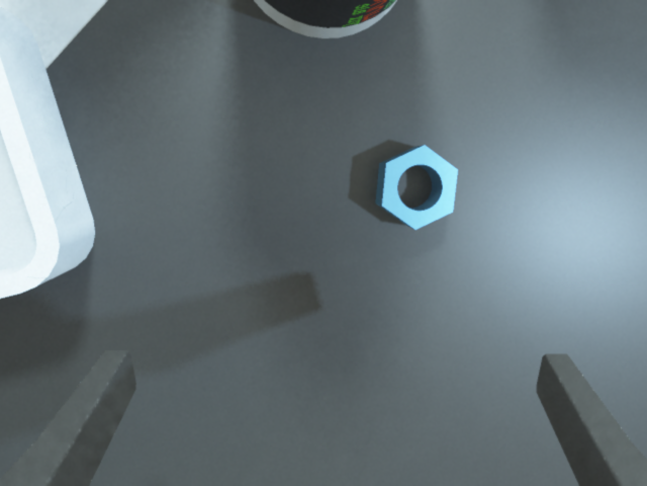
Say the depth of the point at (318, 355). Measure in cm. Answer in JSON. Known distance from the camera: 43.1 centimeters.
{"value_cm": 43.1}
